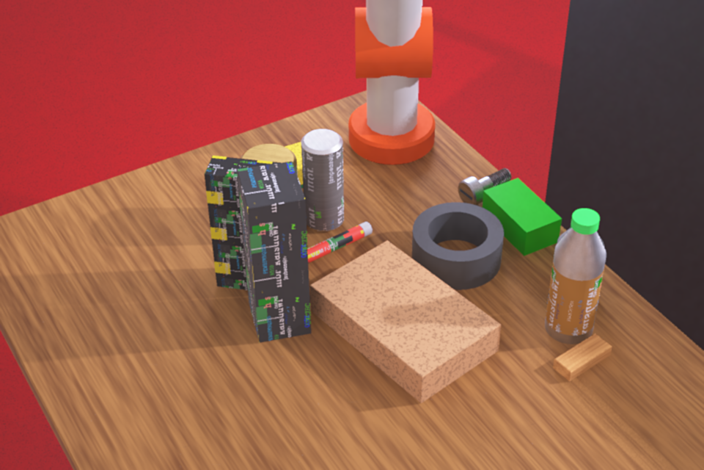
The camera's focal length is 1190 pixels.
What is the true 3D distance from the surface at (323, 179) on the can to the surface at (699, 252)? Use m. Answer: 0.72 m
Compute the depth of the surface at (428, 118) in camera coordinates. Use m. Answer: 1.71 m
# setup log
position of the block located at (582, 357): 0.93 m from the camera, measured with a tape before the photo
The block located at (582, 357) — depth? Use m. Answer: 0.93 m
